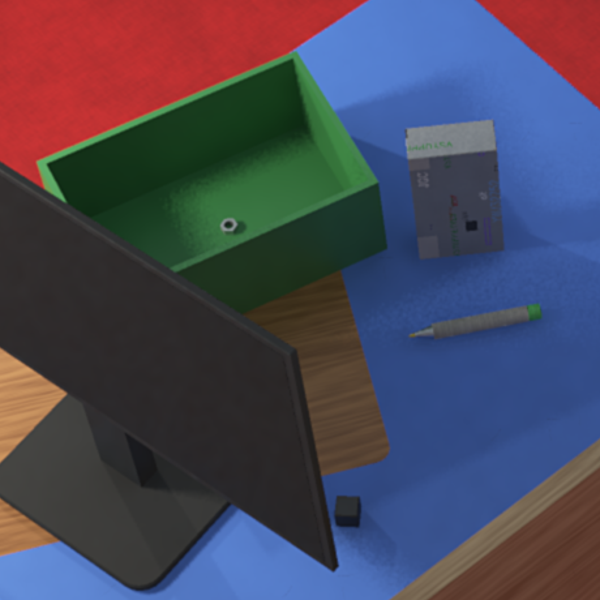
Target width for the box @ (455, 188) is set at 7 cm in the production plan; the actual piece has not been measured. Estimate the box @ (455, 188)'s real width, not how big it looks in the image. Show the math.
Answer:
Depth ≈ 272.7 cm
Opposite edges: (412, 194), (498, 185)
Size in pixels = √((498 - 412)² + (194 - 185)²) = 86 px
Focal length ≈ 2670 px
Physical size = depth · size in pixels / focal length = 272.7 · 86 / 2670 = 8.8 cm
